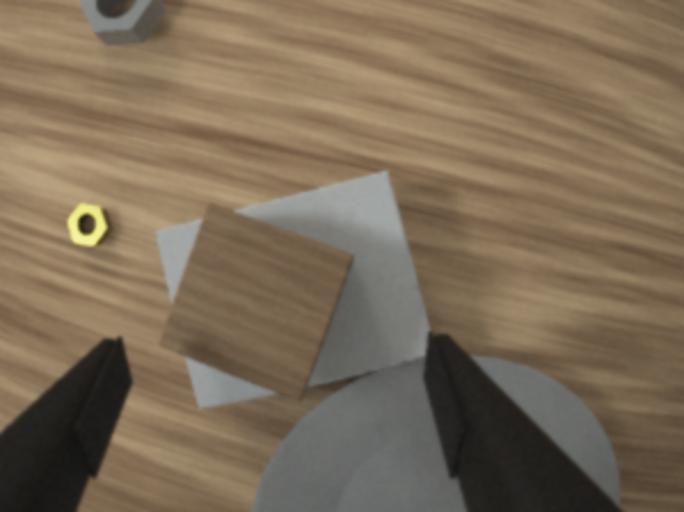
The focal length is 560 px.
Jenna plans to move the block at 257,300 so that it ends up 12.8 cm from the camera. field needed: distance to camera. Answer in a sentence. The block at 257,300 sits about 14.4 cm away.
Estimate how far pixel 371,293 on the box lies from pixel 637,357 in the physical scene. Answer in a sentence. The distance is about 13.2 cm.
